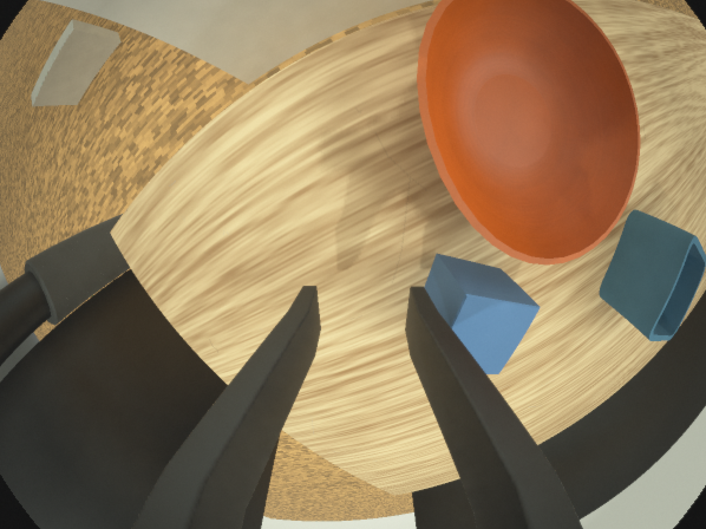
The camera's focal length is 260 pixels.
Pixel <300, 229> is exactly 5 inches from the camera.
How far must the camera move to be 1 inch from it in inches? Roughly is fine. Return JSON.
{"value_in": 4}

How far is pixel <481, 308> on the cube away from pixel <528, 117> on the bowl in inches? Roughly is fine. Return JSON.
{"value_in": 4}

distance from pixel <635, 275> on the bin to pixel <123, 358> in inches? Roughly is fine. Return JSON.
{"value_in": 25}

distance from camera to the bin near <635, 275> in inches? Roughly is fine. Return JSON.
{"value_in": 4}

